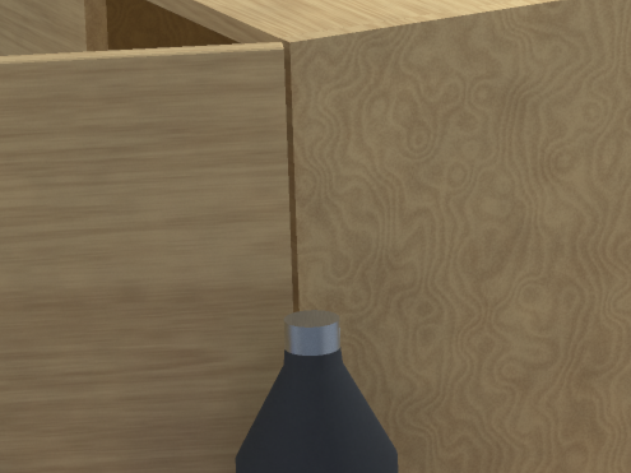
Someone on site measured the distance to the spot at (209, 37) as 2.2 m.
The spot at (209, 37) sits 2.2 m from the camera.
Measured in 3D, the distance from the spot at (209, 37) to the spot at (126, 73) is 0.43 m.
